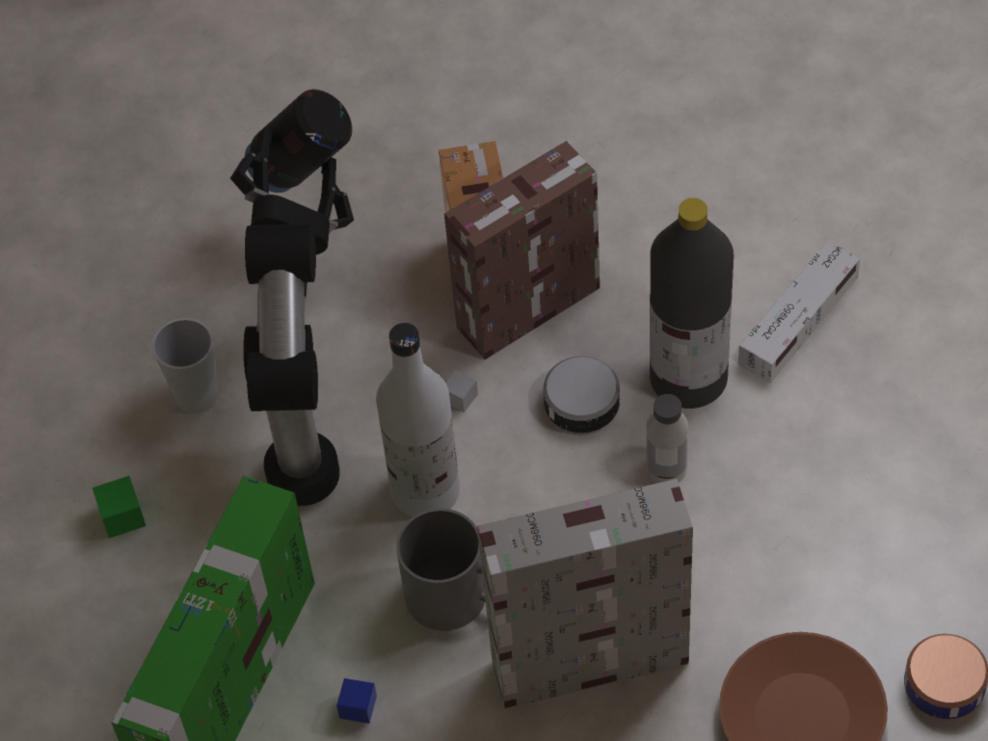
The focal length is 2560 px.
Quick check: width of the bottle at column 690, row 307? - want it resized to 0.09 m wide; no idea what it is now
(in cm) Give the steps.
Distance from the camera ~ 271.8 cm
Endpoints: (650, 303), (731, 303)
Size in the image = 731 - 650 = 81 px
Actual size = distance from the camera * size in the image / focal length = 271.8 * 81 / 2560 = 8.6 cm
